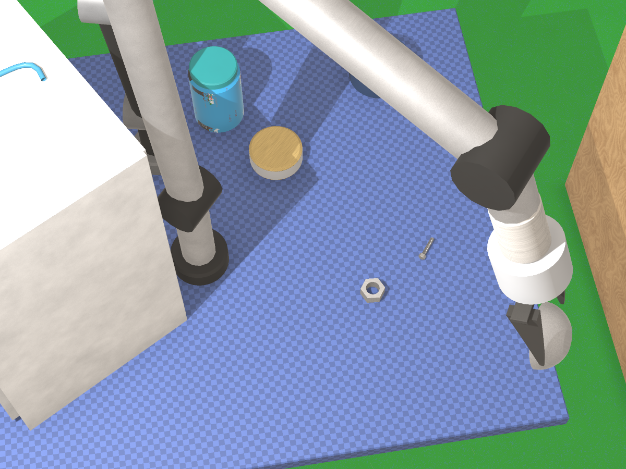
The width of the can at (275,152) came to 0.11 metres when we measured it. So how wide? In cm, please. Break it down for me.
Physical size ≈ 11.0 cm (from the question)
So the width is 11.0 cm.
